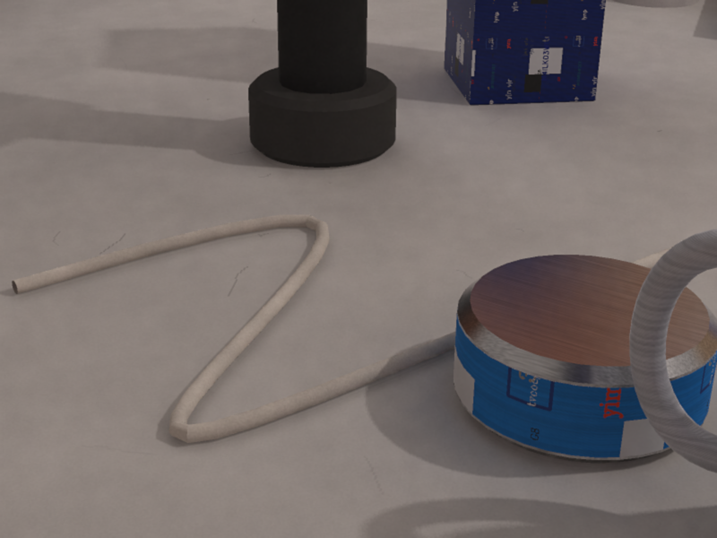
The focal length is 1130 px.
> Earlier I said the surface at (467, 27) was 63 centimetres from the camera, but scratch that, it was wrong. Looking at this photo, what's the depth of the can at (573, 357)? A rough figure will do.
34 centimetres
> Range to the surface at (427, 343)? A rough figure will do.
40 centimetres
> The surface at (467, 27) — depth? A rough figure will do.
66 centimetres
